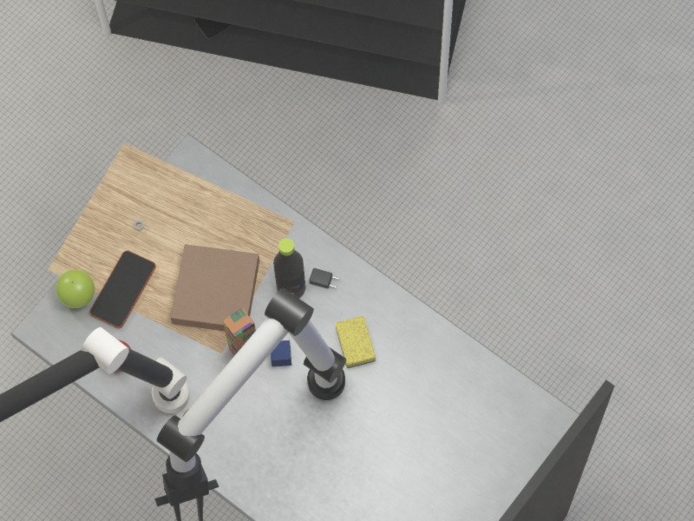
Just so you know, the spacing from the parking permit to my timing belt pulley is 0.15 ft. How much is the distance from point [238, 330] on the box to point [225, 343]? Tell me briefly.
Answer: About 0.6 ft apart.
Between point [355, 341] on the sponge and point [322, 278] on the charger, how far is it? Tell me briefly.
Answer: About 0.5 ft, straight-line.
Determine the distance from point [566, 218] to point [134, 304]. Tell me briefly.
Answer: Close to 4.4 ft.
